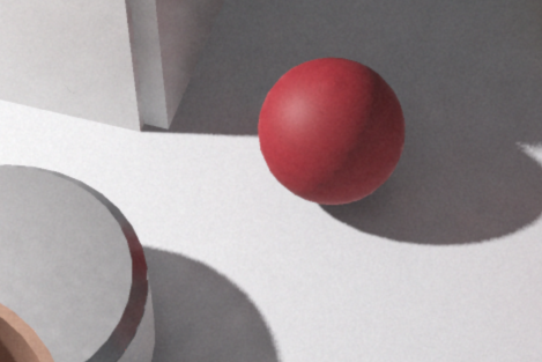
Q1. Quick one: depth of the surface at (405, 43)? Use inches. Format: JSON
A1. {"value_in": 27.6}

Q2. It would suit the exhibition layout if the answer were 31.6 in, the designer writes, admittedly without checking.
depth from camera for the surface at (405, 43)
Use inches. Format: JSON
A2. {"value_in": 27.6}

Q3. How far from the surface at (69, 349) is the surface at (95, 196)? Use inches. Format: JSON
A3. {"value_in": 2}

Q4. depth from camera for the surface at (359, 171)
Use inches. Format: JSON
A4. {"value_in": 25.1}

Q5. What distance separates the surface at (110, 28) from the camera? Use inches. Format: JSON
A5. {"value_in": 25.5}

